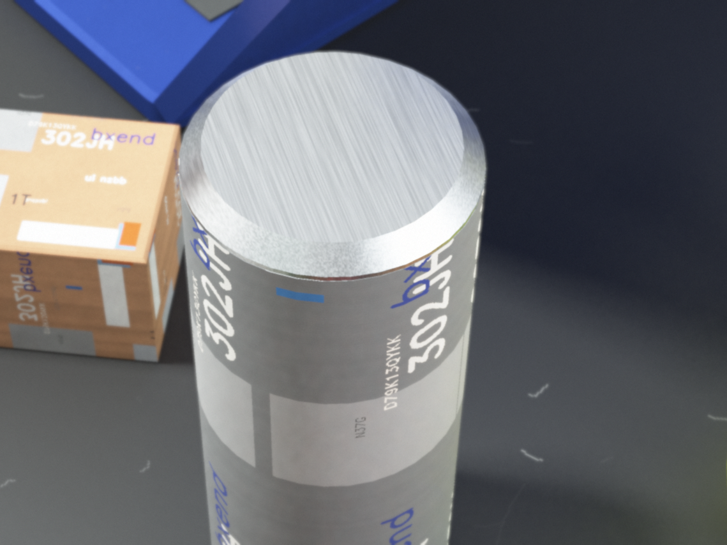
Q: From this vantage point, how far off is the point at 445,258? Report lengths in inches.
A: About 12 inches
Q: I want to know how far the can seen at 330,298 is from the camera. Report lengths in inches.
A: About 11.9 inches
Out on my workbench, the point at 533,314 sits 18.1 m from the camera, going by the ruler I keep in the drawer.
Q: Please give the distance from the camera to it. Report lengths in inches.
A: That 18.1 m doesn't fit this picture. I'd estimate 18.1 inches.
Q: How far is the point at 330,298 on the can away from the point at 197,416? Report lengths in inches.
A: About 5.6 inches
